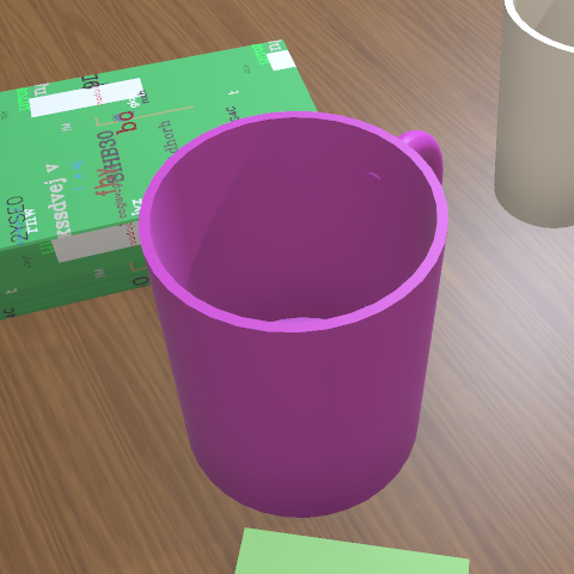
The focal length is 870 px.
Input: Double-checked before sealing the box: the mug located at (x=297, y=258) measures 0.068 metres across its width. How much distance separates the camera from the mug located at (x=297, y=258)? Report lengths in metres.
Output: ~0.273 metres
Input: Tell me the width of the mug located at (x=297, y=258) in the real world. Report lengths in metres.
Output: 0.068 metres
